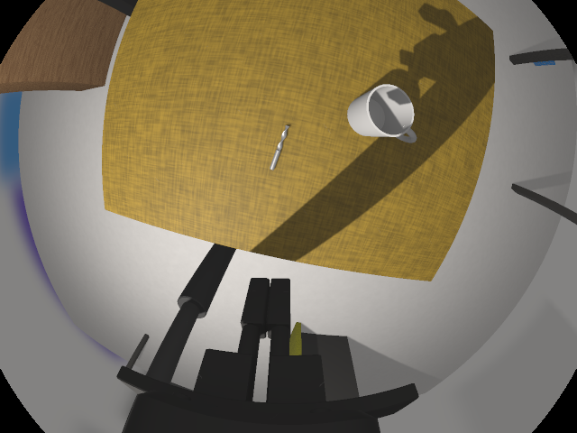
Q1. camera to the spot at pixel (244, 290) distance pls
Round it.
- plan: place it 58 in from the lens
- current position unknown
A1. ~57 in

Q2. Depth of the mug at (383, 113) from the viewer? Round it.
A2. ~12 in

